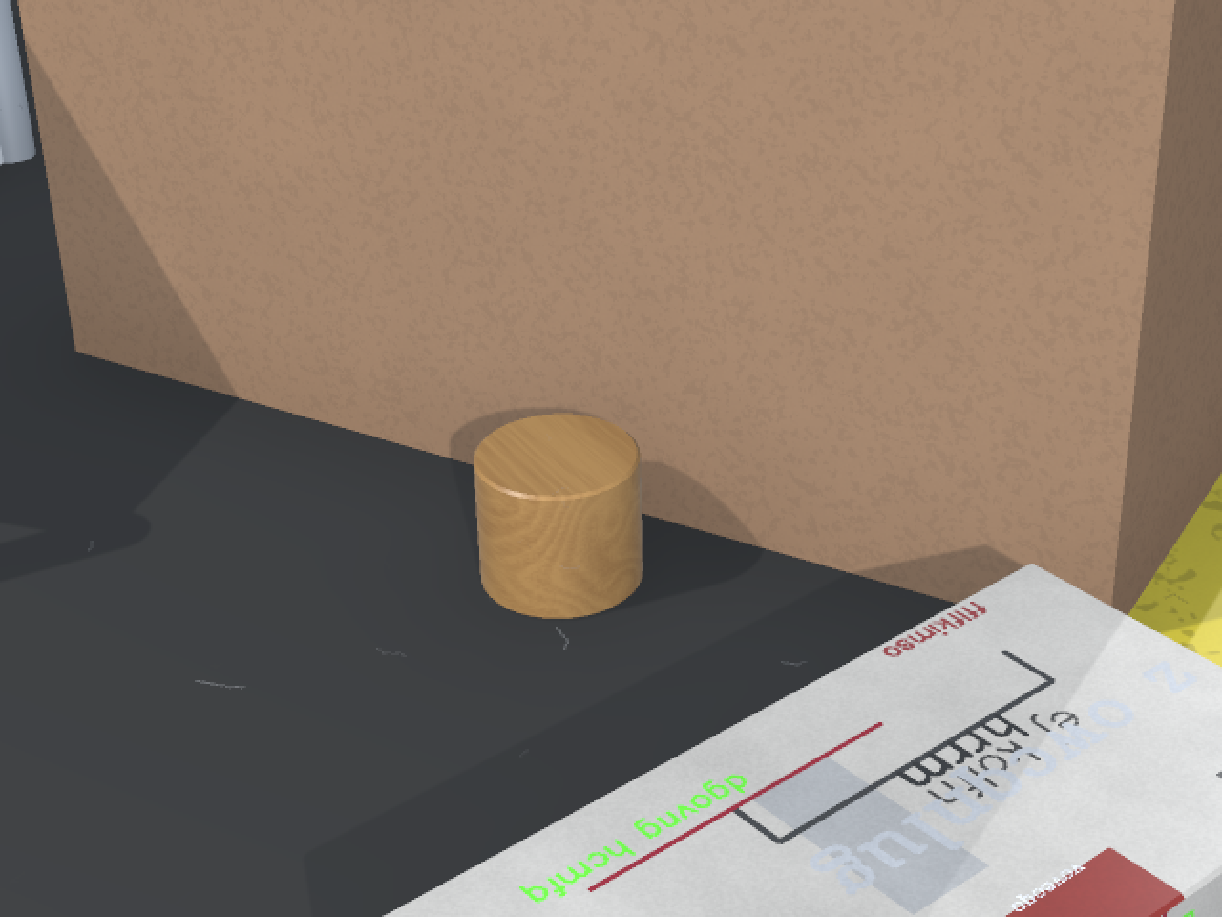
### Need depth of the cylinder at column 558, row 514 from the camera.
Close to 503 millimetres.

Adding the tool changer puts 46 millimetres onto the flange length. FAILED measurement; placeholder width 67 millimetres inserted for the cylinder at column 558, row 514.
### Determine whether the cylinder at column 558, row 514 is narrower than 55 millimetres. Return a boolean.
true

